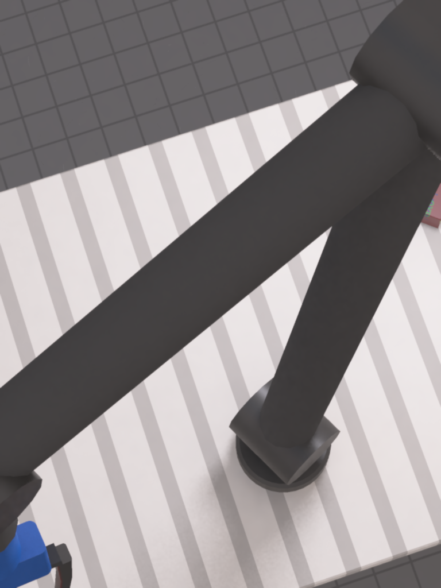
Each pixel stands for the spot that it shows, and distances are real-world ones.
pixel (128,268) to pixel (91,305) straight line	0.06 m
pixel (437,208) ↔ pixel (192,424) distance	0.35 m
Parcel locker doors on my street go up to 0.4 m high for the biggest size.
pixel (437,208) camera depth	1.78 m
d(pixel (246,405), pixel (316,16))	1.26 m
